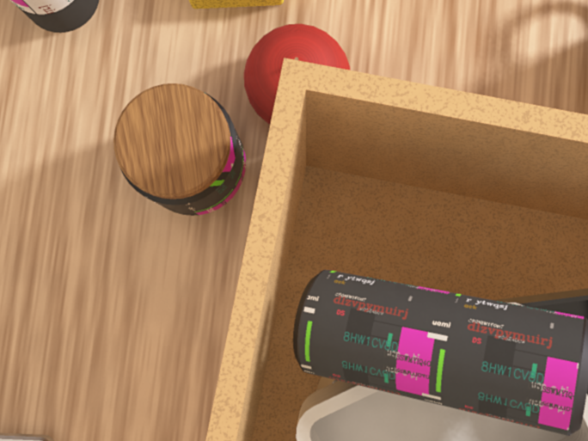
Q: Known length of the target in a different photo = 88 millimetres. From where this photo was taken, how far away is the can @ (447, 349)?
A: 326 millimetres
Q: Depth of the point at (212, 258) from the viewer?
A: 548 millimetres
